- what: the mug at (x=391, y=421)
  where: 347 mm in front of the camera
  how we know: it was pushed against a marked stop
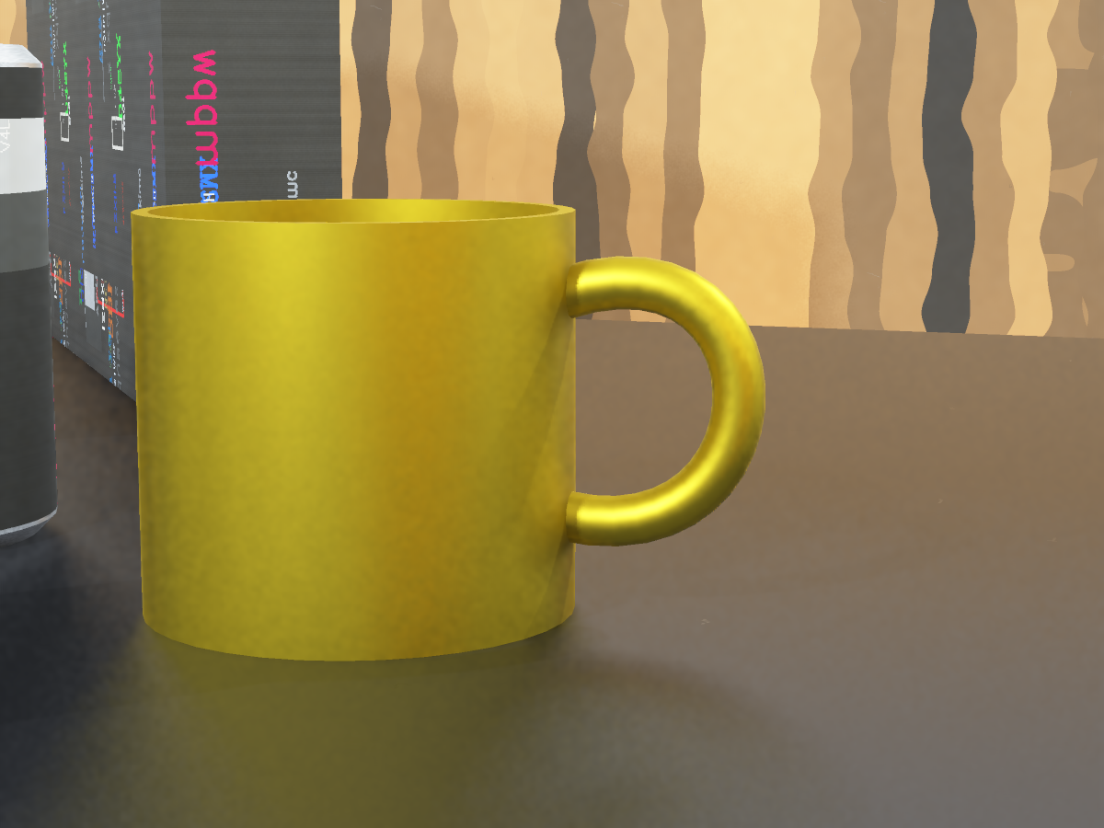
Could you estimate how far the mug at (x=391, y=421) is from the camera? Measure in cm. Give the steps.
Distance: about 34.7 cm (given)
There's nothing to calculate: the depth is 34.7 cm.
